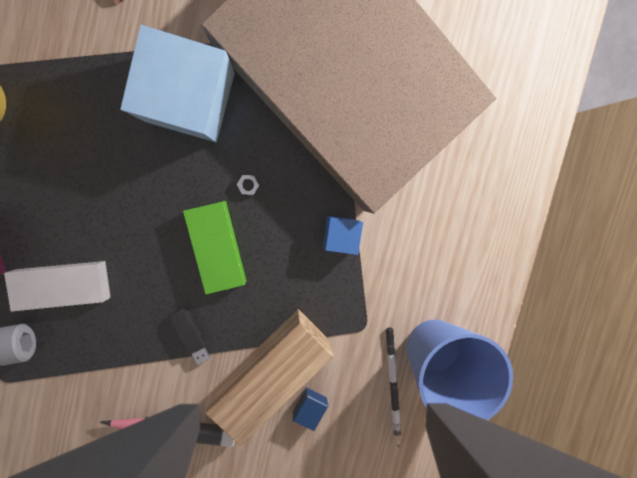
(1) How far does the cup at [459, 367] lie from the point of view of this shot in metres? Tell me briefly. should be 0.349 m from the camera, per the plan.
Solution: Depth: 0.407 m.
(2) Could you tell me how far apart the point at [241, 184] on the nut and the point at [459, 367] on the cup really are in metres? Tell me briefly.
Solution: About 0.254 m, straight-line.
